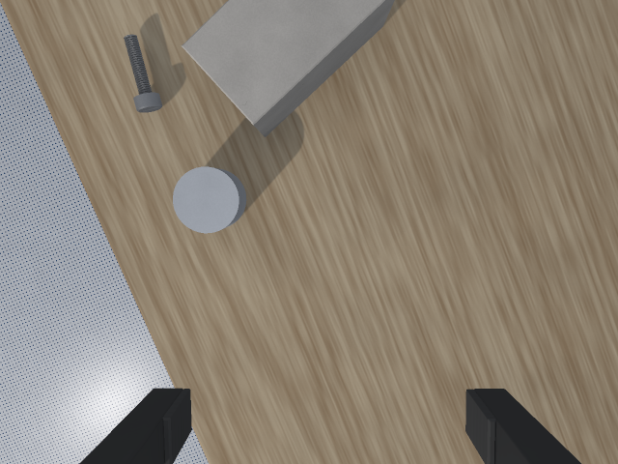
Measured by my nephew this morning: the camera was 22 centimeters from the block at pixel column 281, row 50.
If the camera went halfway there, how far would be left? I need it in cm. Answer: 11cm
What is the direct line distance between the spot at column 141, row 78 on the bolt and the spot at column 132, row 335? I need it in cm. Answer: about 93.7cm
